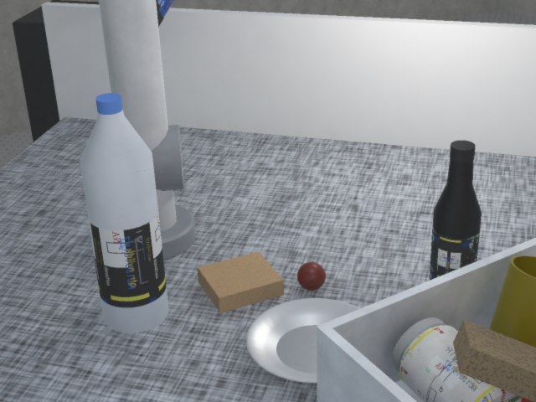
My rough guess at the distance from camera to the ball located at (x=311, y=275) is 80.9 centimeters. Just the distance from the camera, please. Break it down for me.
True size: about 3.8 cm
Edge pixels: (297, 276), (325, 276)
Size in pixels = 325 - 297 = 28 px
Focal length: about 860 px
Depth = focal length * true size / size in pixels = 860 * 3.8 / 28 = 116.7 cm
